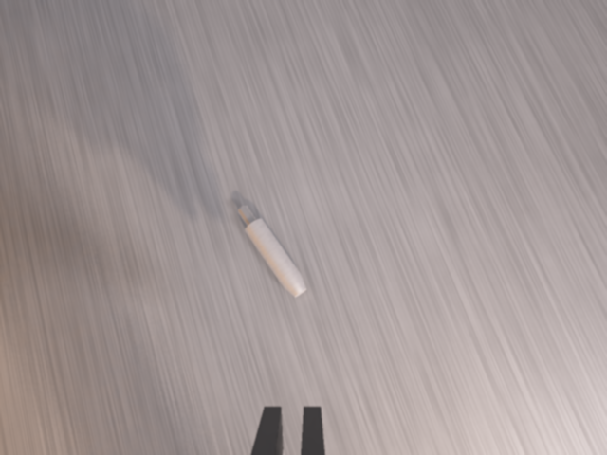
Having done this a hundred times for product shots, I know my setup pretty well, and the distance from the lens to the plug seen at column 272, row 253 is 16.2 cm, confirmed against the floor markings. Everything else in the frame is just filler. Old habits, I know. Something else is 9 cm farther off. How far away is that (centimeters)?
25.2 cm.
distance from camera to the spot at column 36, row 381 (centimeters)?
16.9 cm.
